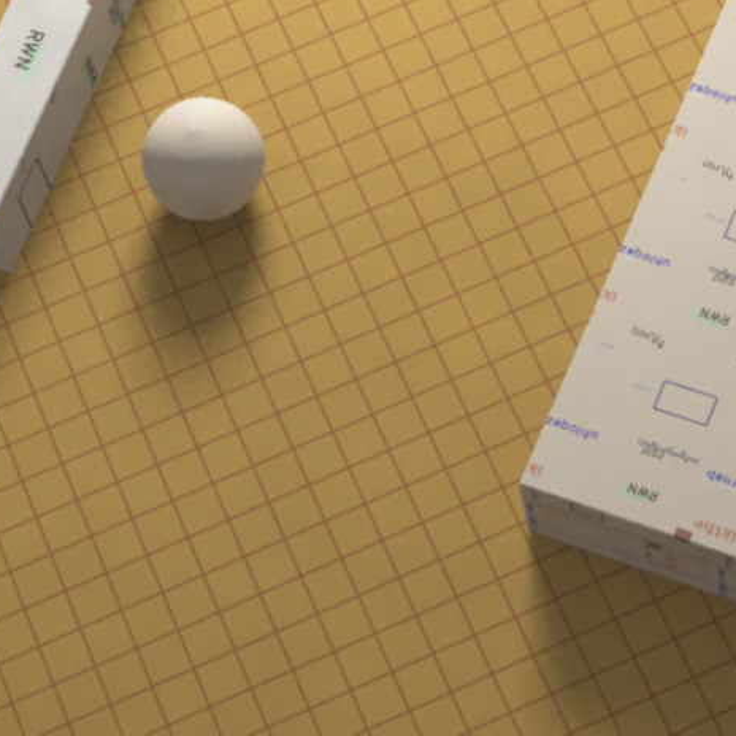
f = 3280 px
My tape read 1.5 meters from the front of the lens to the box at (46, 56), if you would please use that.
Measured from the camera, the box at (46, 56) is 1.5 meters away.
